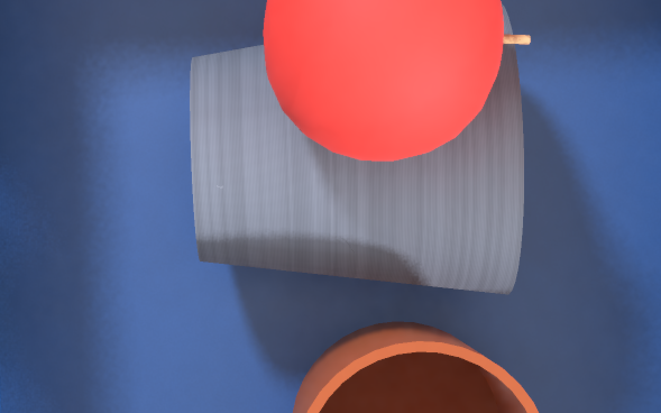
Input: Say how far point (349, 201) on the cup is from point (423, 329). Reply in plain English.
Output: About 7 cm.
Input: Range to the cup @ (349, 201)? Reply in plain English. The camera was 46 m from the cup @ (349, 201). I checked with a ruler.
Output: 46 m can't be right. It looks like about 46 cm.
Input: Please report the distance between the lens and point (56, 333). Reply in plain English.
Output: Its depth is about 53 cm.
